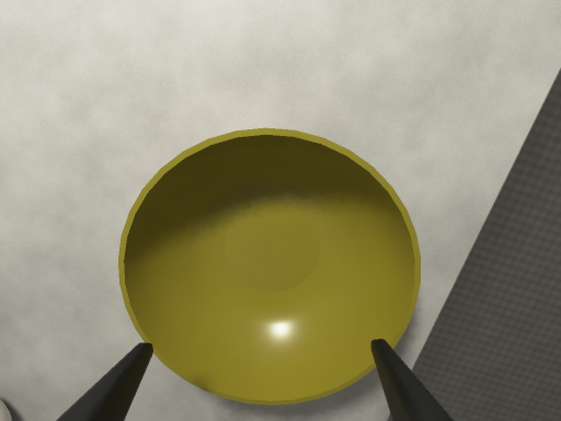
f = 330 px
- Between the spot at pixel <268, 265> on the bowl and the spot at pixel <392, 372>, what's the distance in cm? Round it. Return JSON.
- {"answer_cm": 12}
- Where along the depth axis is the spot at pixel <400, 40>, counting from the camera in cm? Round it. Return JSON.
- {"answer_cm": 19}
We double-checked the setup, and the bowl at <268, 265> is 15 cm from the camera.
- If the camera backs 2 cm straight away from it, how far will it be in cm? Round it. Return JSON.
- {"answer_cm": 17}
